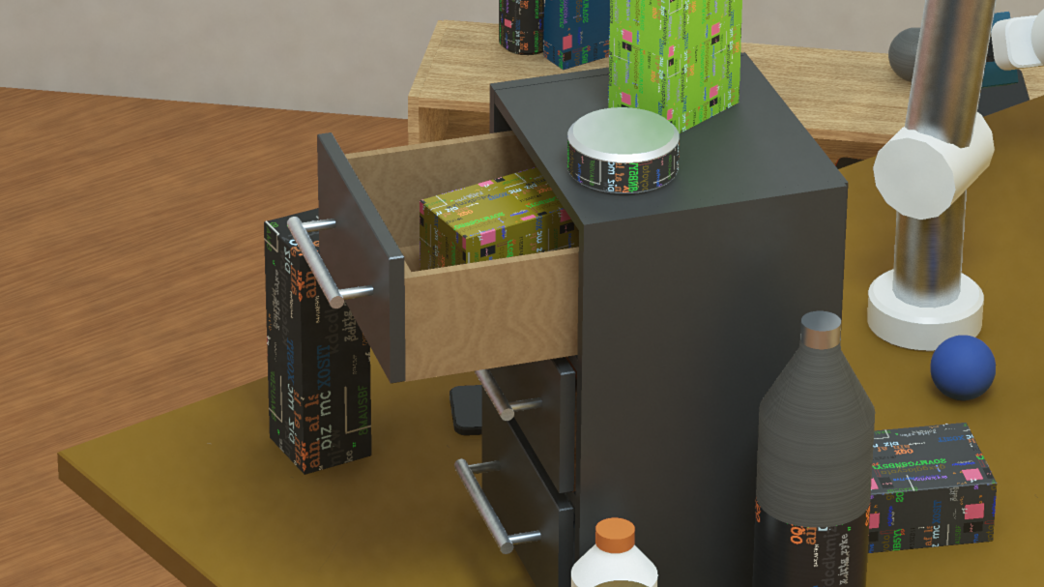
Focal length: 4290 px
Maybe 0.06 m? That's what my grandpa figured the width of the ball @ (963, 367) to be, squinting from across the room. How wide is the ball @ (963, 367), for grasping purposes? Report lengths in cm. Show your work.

Distance ≈ 368.9 cm
Edge pixels: (940, 390), (985, 345)
Span in pixels = √((985 - 940)² + (390 - 345)²) = 64 px
Physical span = distance · span in pixels / focal length = 368.9 · 64 / 4290 = 5.5 cm
